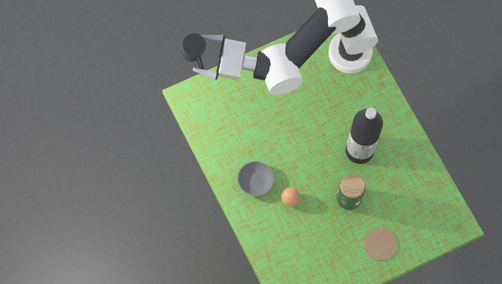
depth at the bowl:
415 centimeters
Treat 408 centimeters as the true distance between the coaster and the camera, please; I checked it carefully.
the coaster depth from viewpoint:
408 centimeters
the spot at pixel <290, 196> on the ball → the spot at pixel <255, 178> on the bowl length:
14 centimeters
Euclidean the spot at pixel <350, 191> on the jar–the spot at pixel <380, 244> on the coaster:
20 centimeters
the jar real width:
8 centimeters
